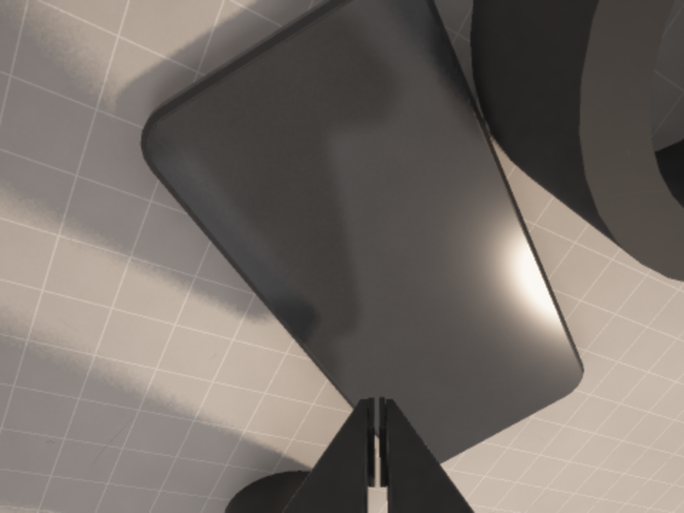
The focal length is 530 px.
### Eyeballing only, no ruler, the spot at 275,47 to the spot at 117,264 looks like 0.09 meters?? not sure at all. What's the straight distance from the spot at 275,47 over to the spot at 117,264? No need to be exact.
Approximately 0.07 meters.

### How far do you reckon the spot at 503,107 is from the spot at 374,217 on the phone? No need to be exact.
Approximately 0.04 meters.

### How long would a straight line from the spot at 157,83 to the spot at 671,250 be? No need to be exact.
Approximately 0.11 meters.

